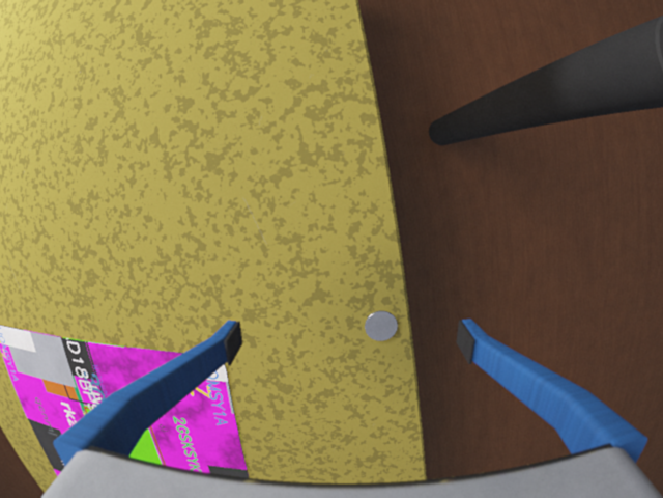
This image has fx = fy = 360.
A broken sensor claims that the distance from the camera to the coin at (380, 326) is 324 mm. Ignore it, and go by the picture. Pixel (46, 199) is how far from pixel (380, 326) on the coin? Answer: It comes to 314 mm.
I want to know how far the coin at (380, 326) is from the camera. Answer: Around 263 mm.
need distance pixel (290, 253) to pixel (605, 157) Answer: It's about 1411 mm.
